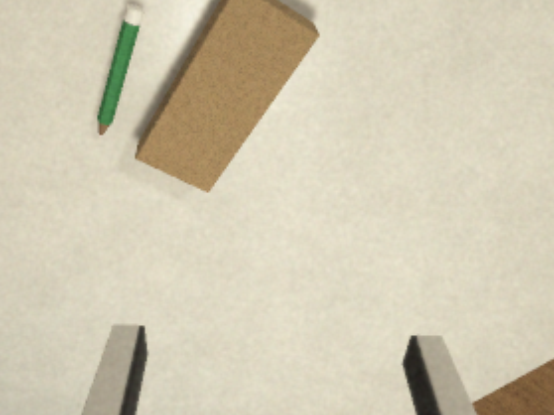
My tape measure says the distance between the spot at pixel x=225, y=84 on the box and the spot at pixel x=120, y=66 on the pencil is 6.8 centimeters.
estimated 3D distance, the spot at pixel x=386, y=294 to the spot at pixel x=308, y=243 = 9.9 centimeters.
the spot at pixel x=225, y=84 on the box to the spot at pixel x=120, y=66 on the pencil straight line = 6.8 centimeters.
